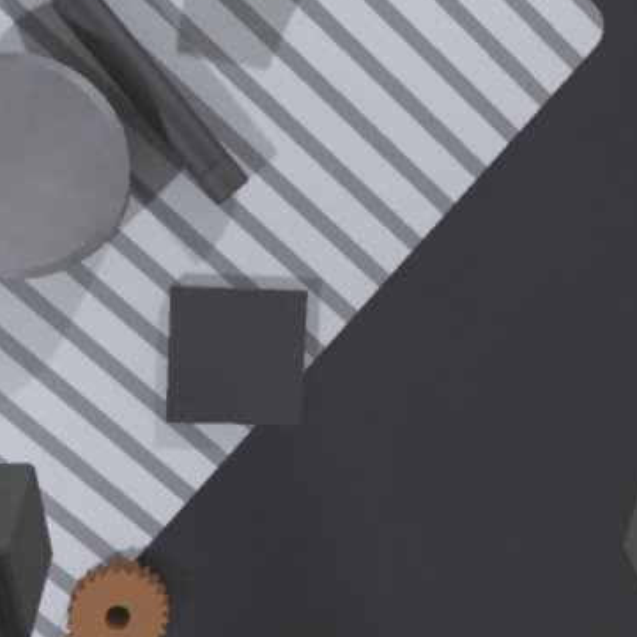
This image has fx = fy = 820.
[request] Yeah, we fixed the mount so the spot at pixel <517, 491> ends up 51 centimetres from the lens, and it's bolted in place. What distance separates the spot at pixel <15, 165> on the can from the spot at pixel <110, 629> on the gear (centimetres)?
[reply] Approx. 26 centimetres
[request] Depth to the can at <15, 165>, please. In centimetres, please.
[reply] Approx. 39 centimetres
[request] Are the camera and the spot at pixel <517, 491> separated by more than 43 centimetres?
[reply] Yes
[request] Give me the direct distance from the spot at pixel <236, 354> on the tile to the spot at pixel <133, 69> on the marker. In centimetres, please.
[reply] Approx. 16 centimetres
